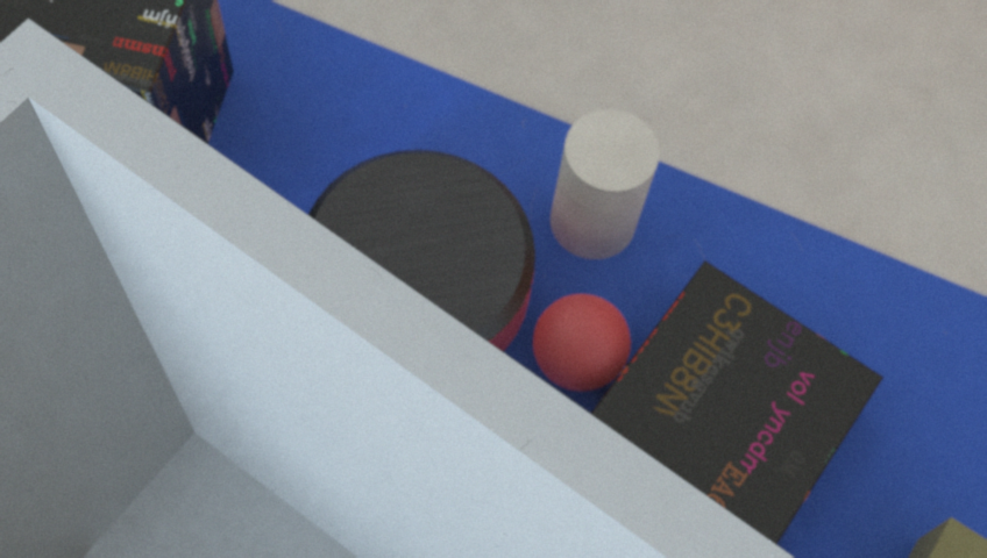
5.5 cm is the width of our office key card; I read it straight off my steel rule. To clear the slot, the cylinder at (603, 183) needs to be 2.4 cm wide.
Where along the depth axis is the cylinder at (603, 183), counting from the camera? 44.9 cm
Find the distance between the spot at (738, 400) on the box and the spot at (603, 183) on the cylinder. 8.9 cm
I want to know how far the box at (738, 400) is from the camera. 44.5 cm
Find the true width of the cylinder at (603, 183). 3.2 cm
